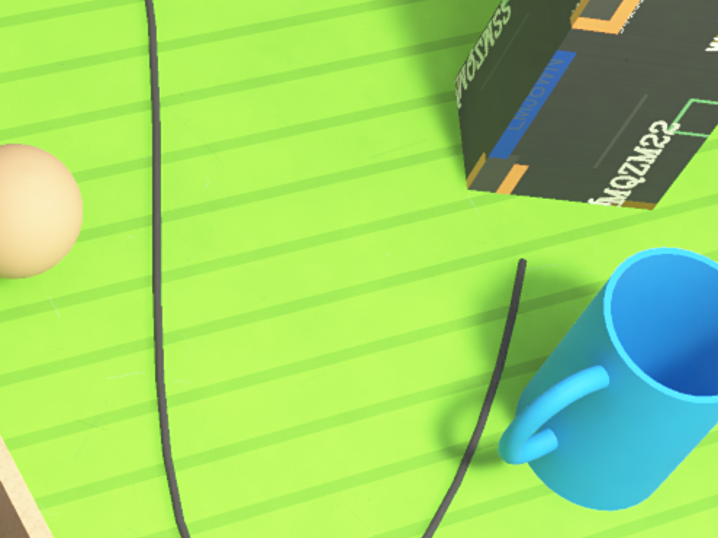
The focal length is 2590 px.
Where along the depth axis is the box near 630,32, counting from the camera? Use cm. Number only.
110.1
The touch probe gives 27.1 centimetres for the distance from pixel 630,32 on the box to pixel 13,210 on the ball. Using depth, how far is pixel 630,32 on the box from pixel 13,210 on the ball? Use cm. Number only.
27.1
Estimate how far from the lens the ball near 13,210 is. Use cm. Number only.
105.8
